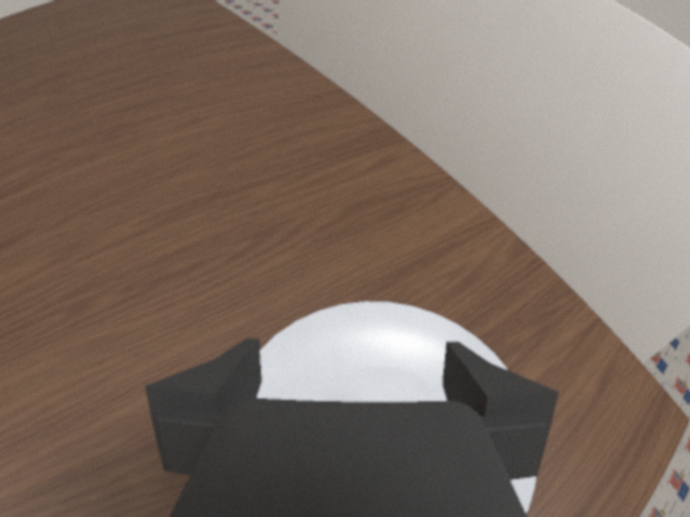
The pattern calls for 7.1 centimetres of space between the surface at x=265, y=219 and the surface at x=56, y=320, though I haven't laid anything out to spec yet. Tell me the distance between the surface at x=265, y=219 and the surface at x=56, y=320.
16.5 centimetres
